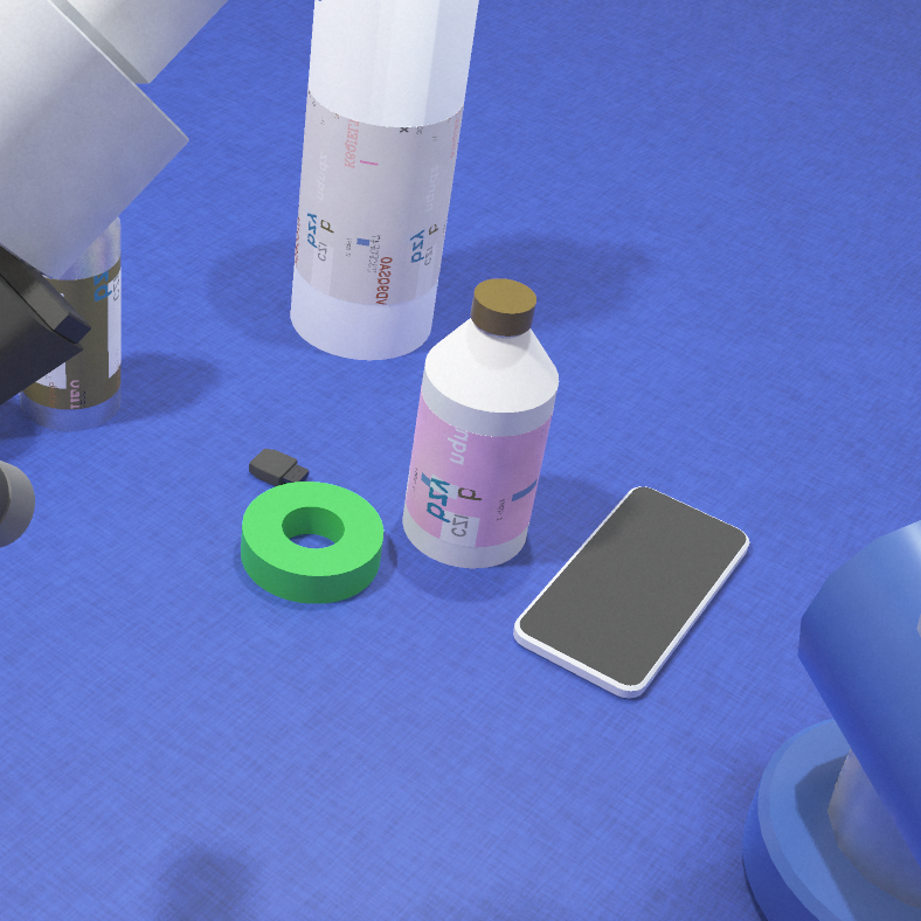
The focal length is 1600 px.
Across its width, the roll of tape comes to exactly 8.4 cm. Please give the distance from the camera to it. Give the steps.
True size = 8.4 cm (your figure)
Endpoints: (241, 542), (381, 542)
Size in pixels = 381 - 241 = 140 px
Depth = focal length * true size / size in pixels = 1600 * 8.4 / 140 = 96.0 cm
